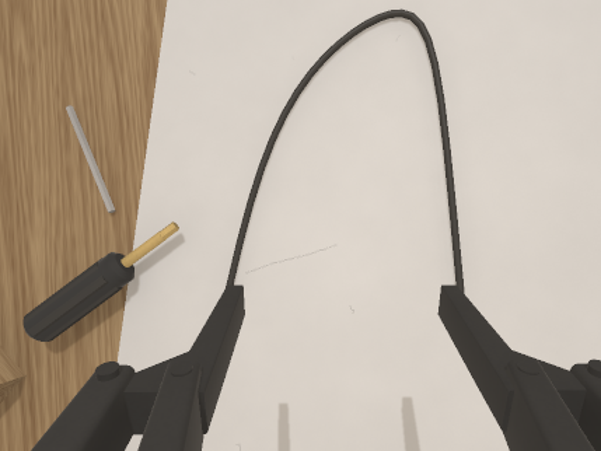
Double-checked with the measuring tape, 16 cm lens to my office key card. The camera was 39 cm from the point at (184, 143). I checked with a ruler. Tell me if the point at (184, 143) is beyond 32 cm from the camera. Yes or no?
Yes.
